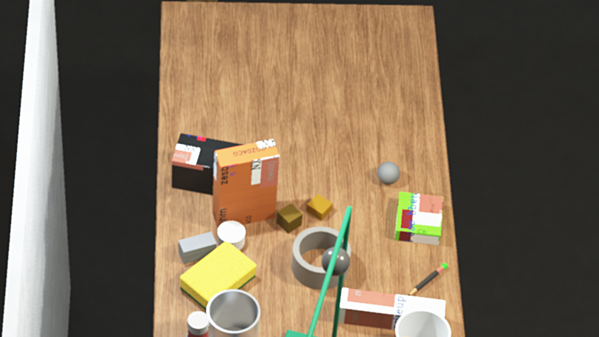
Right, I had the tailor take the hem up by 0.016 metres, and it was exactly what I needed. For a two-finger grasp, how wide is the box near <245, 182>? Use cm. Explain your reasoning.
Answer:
Distance ≈ 330.7 cm
Edges: (214, 183), (277, 185)
Span in the image = √((277 − 214)² + (185 − 183)²) = 63 px
Focal length ≈ 1990 px
Real span = distance × span in the image / focal length = 330.7 × 63 / 1990 = 10.5 cm
